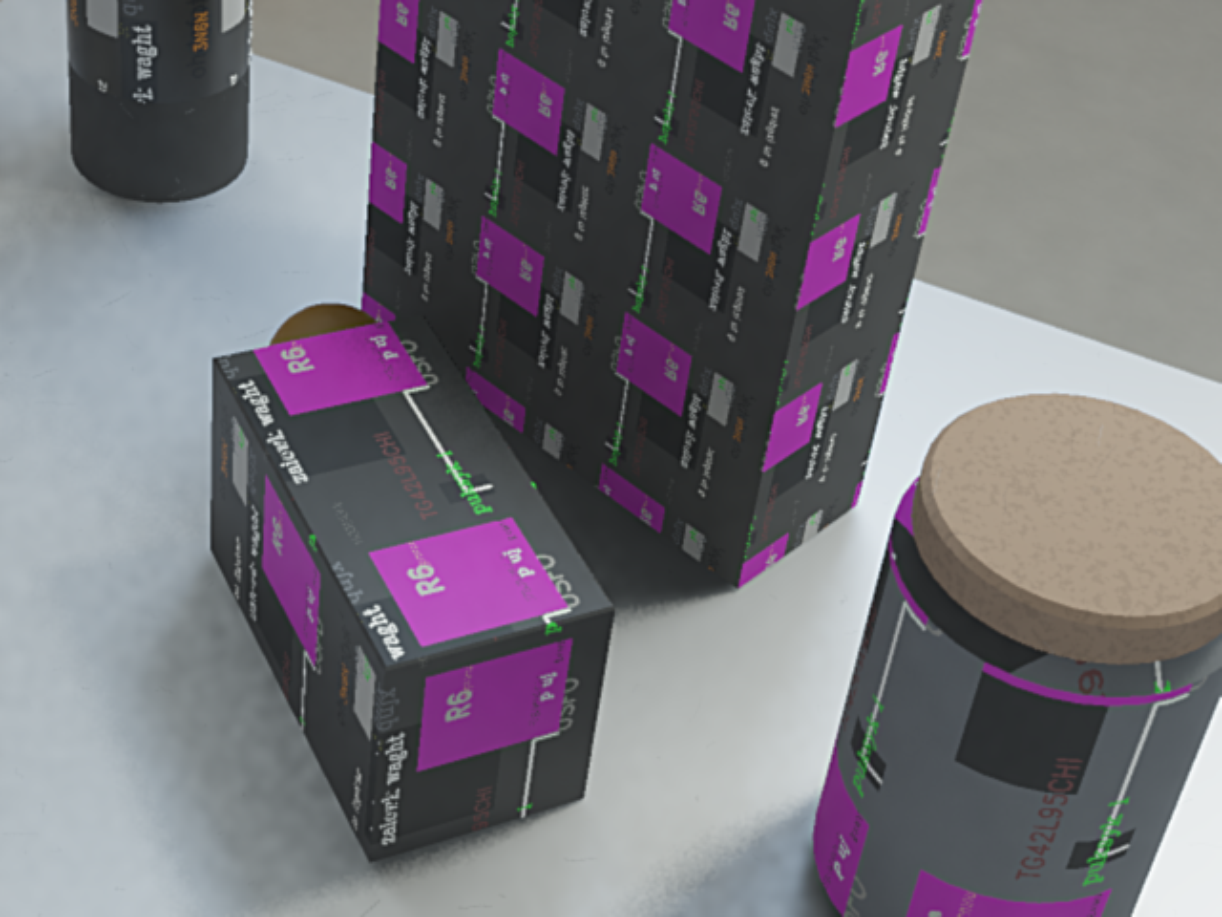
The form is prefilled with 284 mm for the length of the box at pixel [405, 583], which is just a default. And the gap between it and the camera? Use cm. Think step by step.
True size ~ 14.1 cm
Edge pixels: (292, 343), (531, 813)
Size in pixels = sqrt((531 - 292)**2 + (813 - 343)**2) = 527 px
Focal length ~ 2490 px
Distance from the camera = focal length * true size / size in pixels = 2490 * 14.1 / 527 = 66.6 cm
